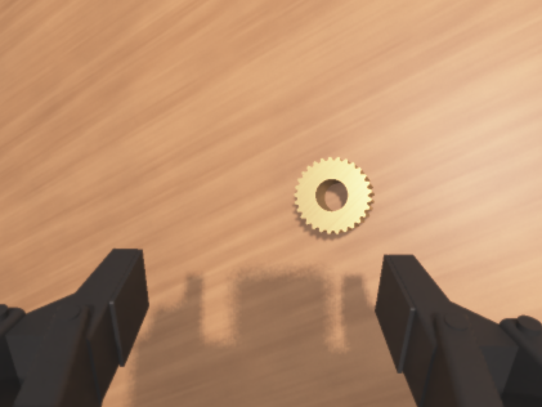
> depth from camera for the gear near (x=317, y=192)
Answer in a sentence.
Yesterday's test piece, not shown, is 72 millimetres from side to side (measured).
Its depth is about 185 millimetres.
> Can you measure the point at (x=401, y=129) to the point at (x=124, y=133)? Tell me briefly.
Estimated: 164 millimetres.
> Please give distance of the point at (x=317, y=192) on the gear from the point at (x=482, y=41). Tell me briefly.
Straight line: 104 millimetres.
